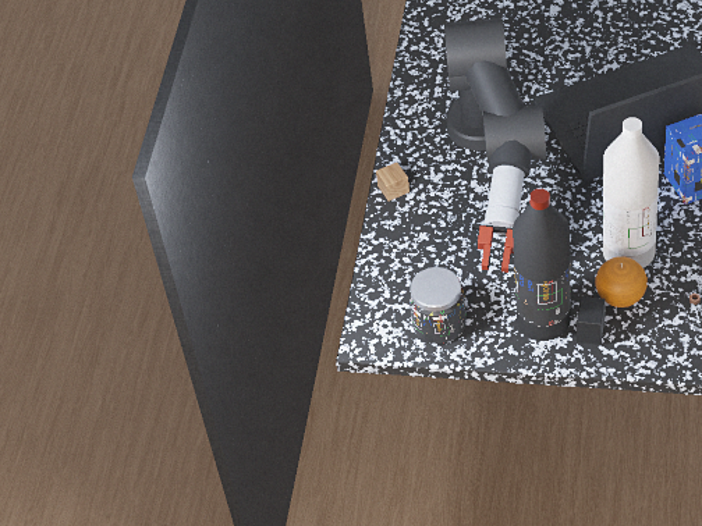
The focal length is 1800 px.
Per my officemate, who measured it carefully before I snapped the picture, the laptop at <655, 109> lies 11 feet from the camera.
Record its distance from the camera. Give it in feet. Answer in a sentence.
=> The camera is separated from the laptop at <655, 109> by 11 feet.
